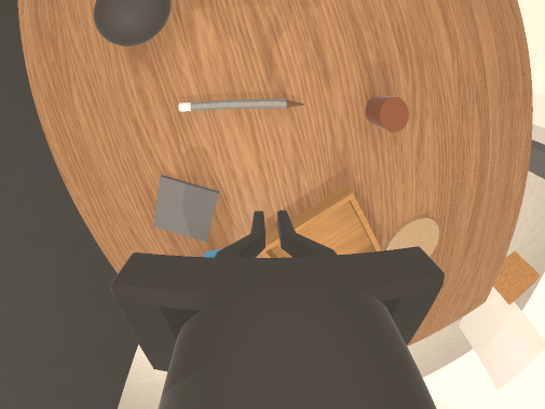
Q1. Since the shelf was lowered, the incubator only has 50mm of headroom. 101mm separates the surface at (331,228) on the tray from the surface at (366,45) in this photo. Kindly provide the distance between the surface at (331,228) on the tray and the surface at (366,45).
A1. 101mm

